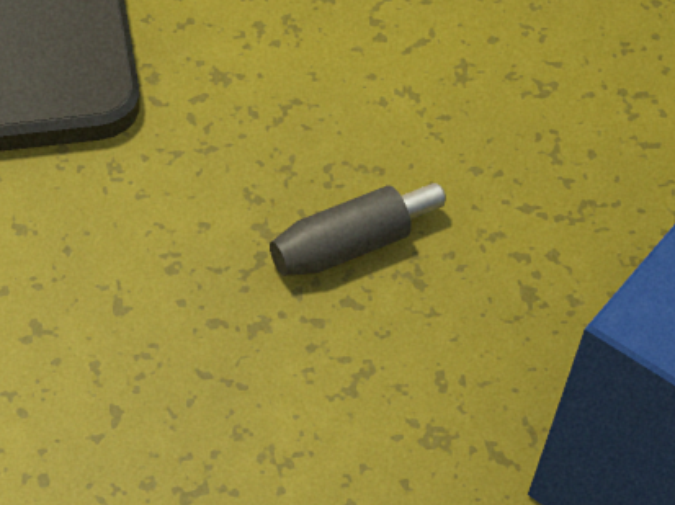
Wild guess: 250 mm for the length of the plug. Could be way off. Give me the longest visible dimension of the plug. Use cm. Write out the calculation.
Depth ≈ 35.1 cm
Endpoints: (273, 260), (443, 192)
Size in pixels = √((443 - 273)² + (260 - 192)²) = 183 px
Focal length ≈ 1660 px
Physical size = depth · size in pixels / focal length = 35.1 · 183 / 1660 = 3.9 cm
